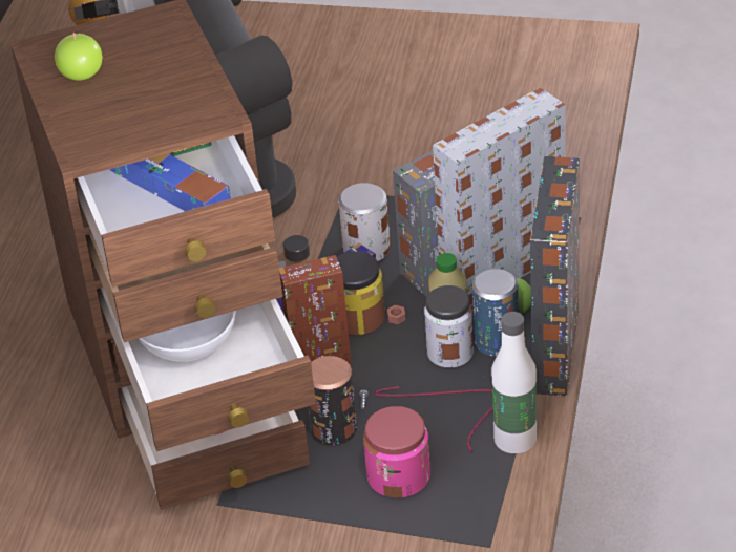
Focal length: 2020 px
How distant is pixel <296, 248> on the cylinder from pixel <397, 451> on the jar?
I get 1.8 feet.
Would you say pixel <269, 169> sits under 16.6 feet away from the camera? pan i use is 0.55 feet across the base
yes
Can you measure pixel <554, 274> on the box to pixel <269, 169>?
Looks like 2.1 feet.
